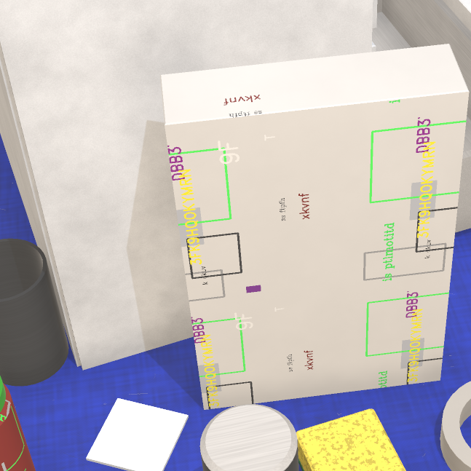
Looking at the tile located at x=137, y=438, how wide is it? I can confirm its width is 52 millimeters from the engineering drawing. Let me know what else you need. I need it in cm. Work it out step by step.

Real span = 5.2 cm (your figure)
Answer: 5.2 cm
